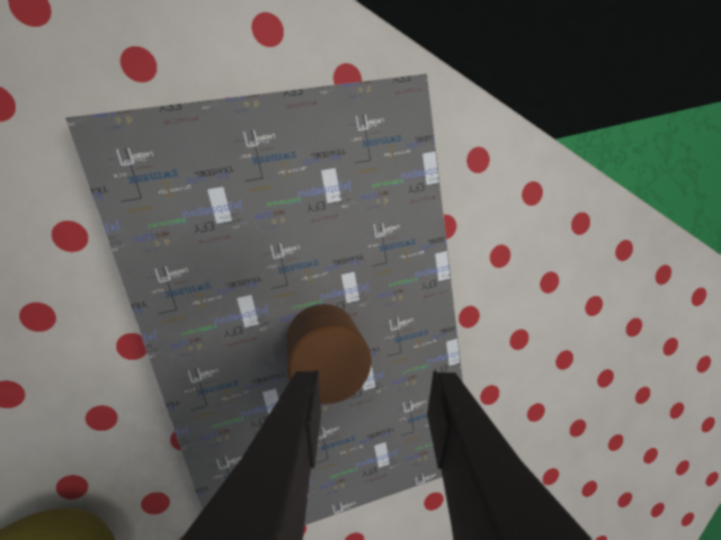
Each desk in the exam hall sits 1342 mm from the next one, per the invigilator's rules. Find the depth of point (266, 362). 188 mm.
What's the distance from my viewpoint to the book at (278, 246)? 178 mm.
